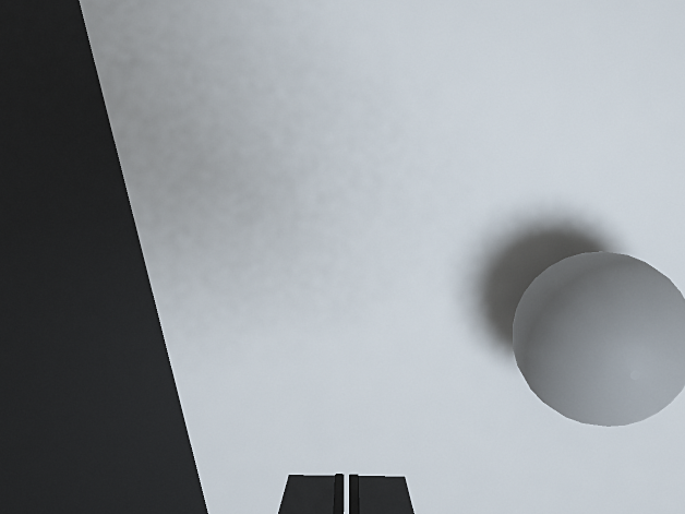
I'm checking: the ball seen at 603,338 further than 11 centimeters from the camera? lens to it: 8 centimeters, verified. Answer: no
